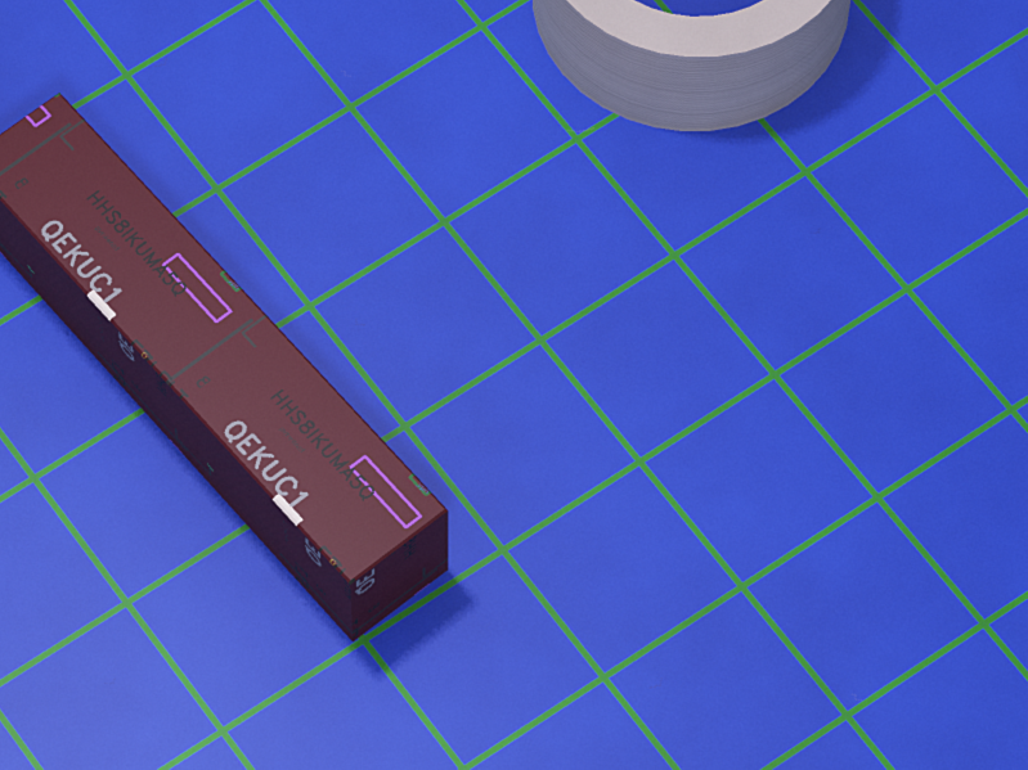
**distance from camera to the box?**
1.52 m

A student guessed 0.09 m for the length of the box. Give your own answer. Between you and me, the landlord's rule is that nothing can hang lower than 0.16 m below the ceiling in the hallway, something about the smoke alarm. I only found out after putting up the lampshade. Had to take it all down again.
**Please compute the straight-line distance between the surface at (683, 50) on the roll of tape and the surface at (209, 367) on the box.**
0.19 m

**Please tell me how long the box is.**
0.2 m

